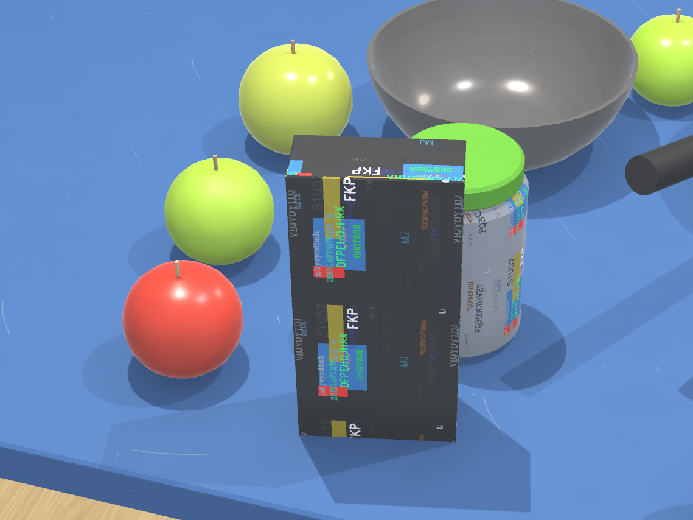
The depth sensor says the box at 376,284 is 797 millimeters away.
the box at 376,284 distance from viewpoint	797 millimeters.
